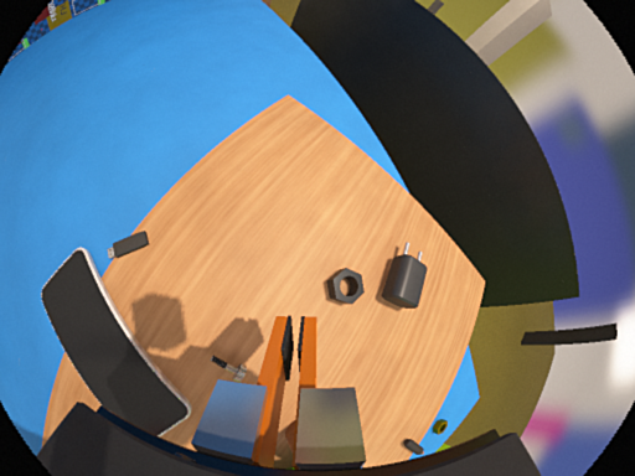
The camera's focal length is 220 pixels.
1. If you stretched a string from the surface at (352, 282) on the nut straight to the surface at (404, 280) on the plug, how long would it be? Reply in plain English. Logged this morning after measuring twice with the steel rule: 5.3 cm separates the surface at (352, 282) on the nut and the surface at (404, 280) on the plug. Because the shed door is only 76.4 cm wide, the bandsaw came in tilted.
Using the given value, 5.3 cm.
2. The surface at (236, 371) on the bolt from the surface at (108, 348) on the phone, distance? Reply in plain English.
Straight line: 12 cm.
